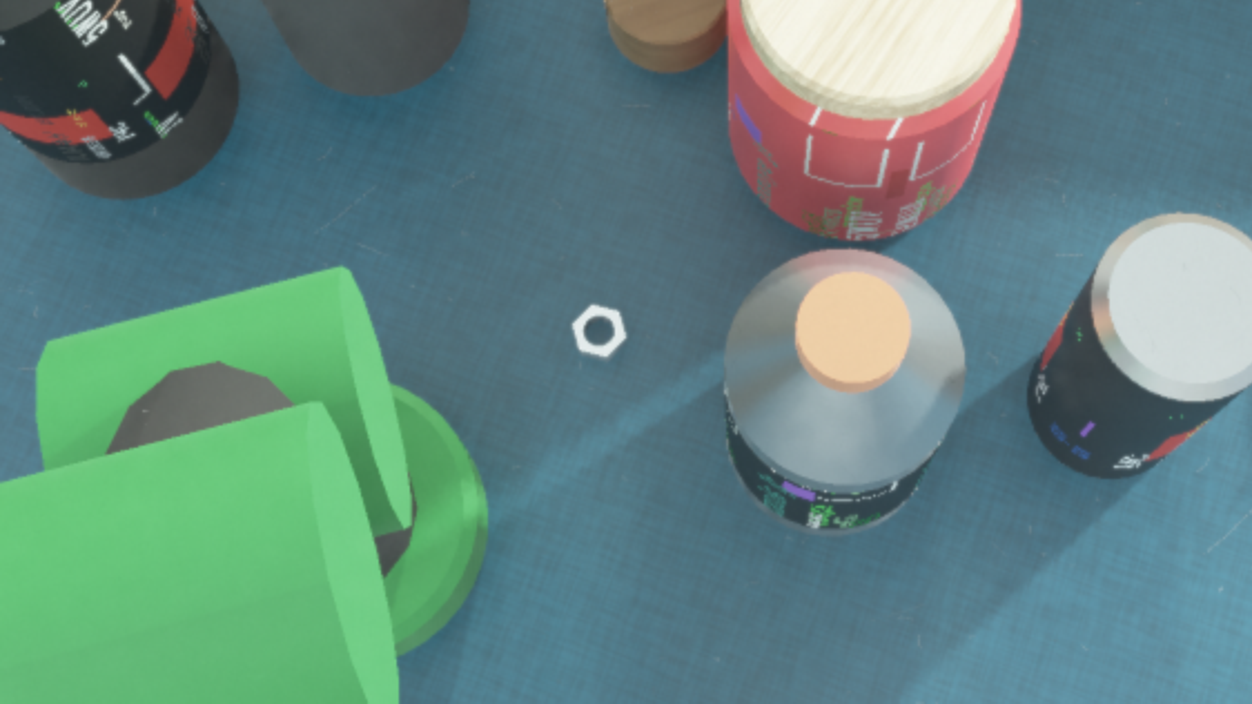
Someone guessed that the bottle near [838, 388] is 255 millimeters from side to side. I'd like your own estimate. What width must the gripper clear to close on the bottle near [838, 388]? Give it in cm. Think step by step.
Distance ≈ 55.5 cm
Endpoints: (725, 393), (961, 393)
Size in pixels = 961 - 725 = 236 px
Focal length ≈ 1960 px
Real size = distance × size in pixels / focal length = 55.5 × 236 / 1960 = 6.7 cm
